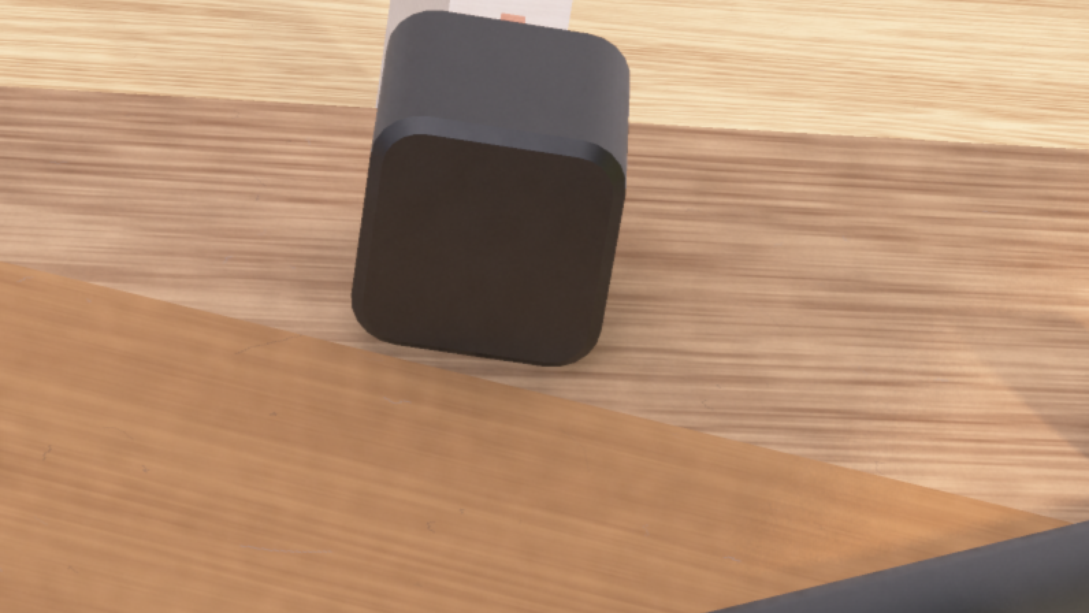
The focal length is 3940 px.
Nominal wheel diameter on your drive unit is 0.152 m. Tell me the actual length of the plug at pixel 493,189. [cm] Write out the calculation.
Depth ≈ 61.6 cm
Endpoints: (471, 354), (521, 16)
Size in pixels = √((521 - 471)² + (354 - 16)²) = 342 px
Real size = depth · size in pixels / focal length = 61.6 · 342 / 3940 = 5.3 cm
